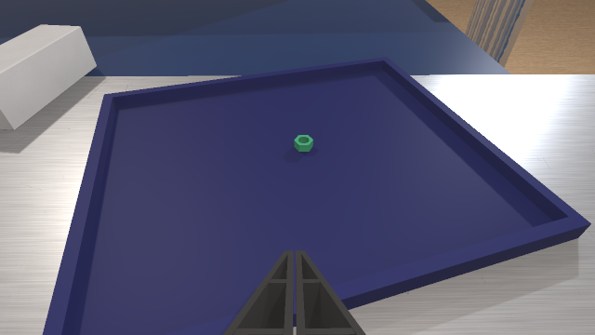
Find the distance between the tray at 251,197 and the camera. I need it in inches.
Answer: 6.5
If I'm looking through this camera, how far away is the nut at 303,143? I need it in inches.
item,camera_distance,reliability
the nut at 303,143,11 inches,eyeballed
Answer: 7.5
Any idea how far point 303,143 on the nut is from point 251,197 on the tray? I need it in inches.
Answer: 1.8
